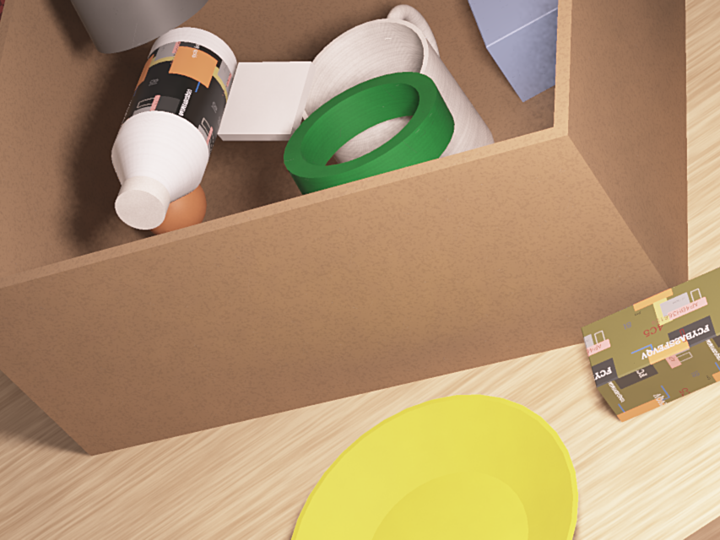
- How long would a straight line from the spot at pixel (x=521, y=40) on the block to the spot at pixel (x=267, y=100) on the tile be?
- 0.5 feet
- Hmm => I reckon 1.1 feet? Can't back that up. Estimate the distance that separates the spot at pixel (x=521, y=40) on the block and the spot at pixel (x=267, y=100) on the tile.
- 0.5 feet
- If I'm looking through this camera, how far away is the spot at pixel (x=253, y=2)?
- 5.1 feet
